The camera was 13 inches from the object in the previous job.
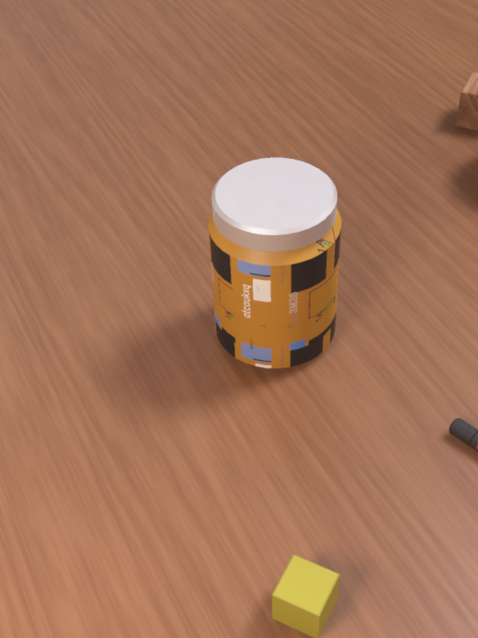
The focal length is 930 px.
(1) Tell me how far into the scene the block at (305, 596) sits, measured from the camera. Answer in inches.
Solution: 16.1 inches.
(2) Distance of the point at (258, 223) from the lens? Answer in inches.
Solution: 18.4 inches.
